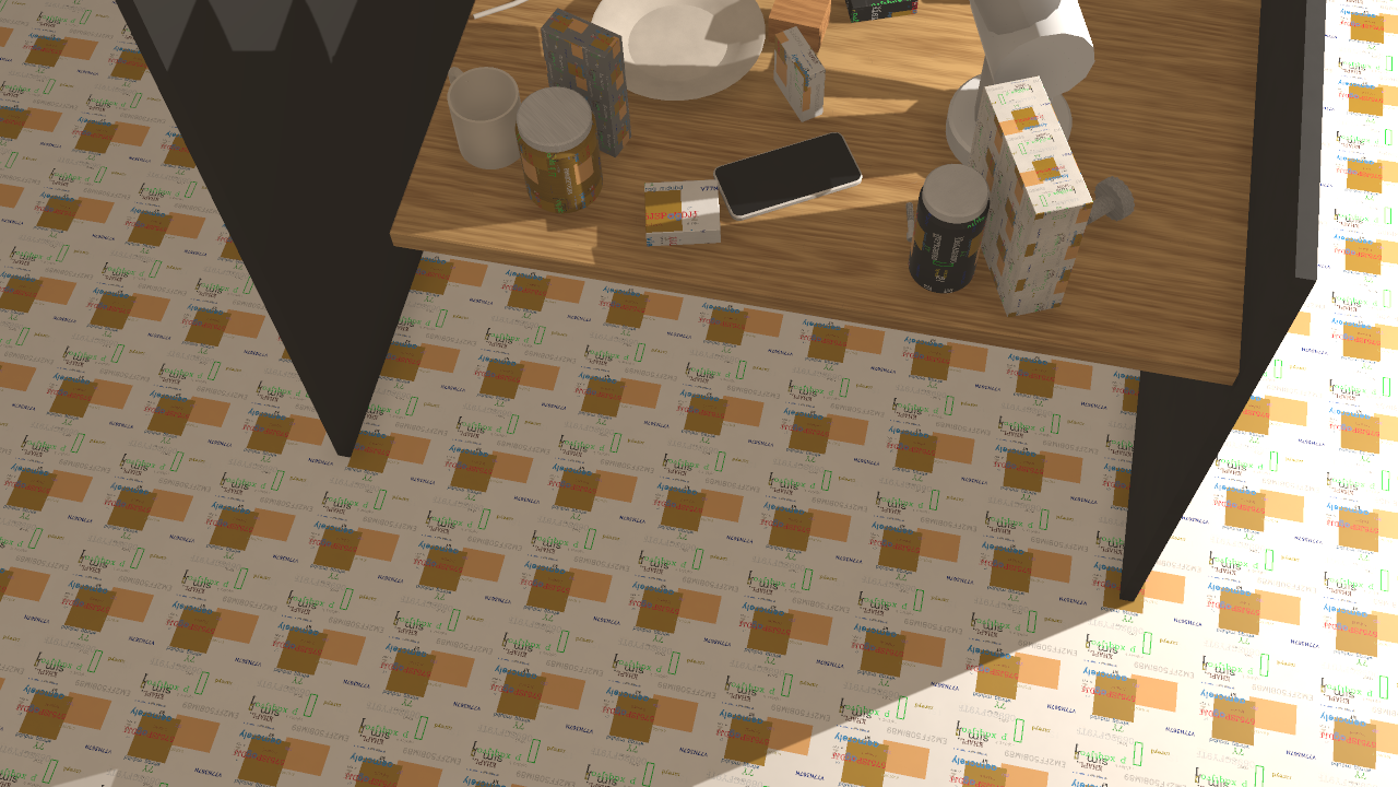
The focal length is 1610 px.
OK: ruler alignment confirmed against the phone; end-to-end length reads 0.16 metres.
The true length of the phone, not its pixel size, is 0.16 metres.
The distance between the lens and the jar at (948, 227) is 1.66 metres.
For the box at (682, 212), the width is 0.08 metres.
